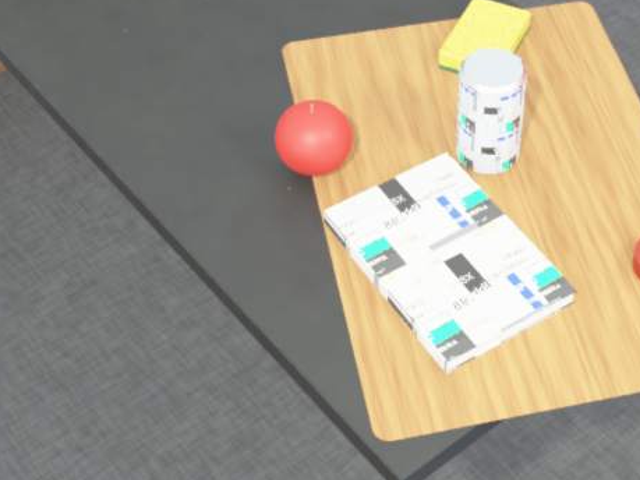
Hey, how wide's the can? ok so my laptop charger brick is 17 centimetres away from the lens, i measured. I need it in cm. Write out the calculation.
Distance: about 126.4 cm
Edges: (457, 110), (522, 112)
Size in the image = sqrt((522 - 457)^2 + (112 - 110)^2) = 65 px
Focal length: about 1270 px
Physical size = distance * size in the image / focal length = 126.4 * 65 / 1270 = 6.5 cm
